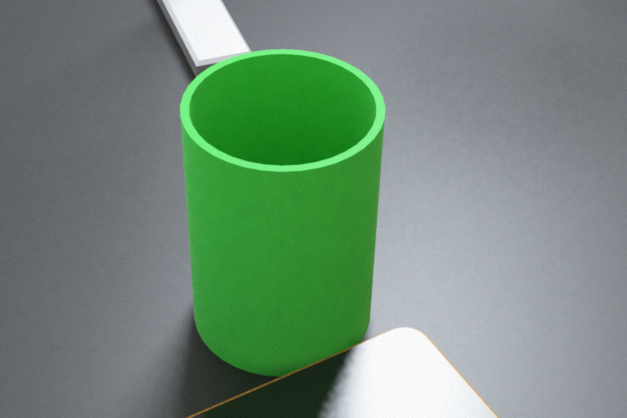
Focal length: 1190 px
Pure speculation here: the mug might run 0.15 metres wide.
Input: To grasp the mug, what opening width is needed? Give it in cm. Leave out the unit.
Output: 6.8
